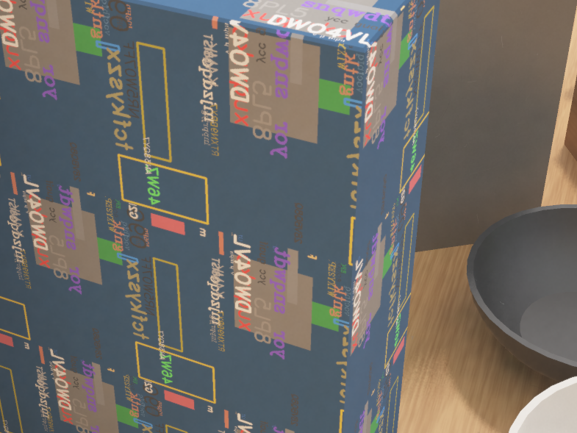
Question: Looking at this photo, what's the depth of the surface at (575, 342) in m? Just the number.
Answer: 0.499

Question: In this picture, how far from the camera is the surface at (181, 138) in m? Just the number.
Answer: 0.302

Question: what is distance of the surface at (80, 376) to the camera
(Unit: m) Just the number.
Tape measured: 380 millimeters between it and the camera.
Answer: 0.38

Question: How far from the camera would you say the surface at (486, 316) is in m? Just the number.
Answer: 0.466

